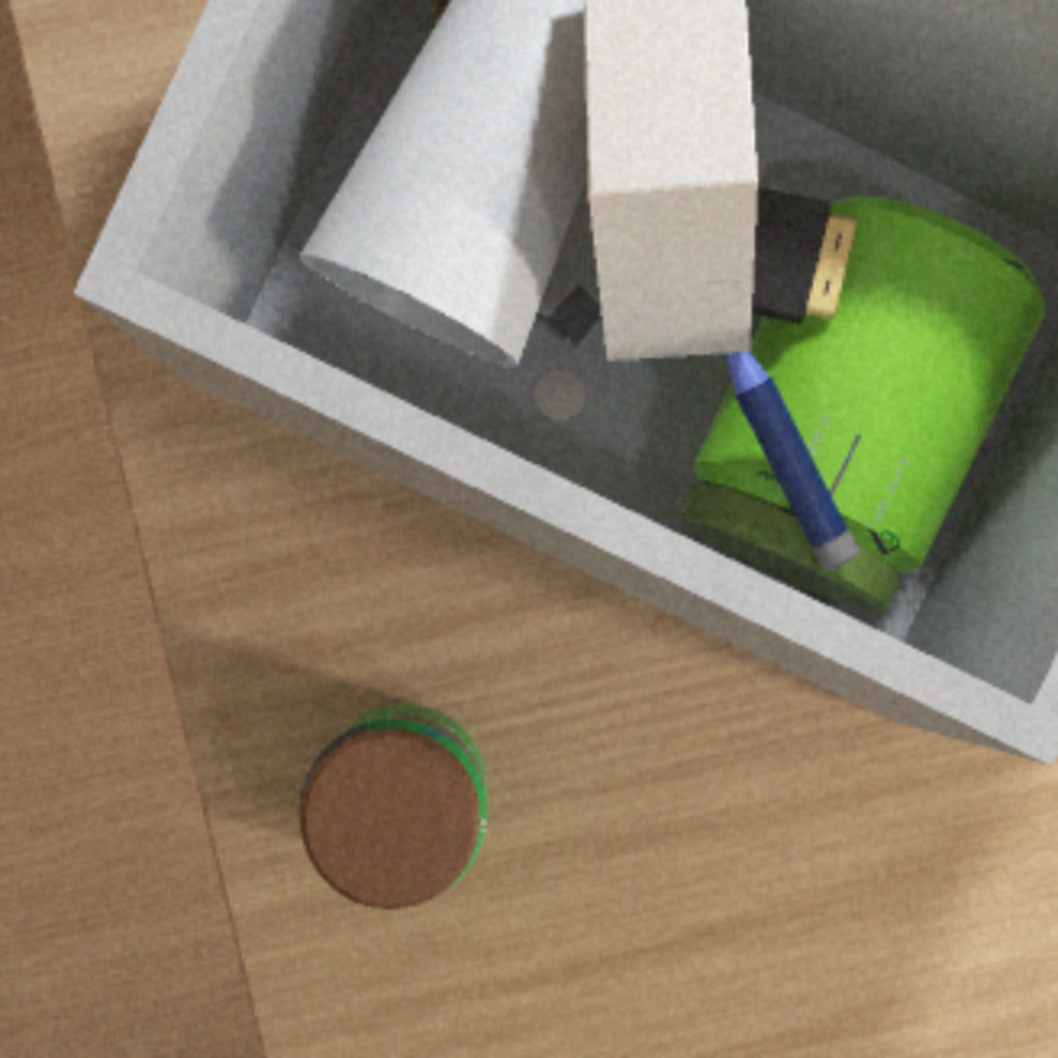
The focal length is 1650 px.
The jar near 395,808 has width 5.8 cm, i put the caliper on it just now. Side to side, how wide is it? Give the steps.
Actual size = 5.8 cm (as stated)
There's nothing to calculate: the width is 5.8 cm.
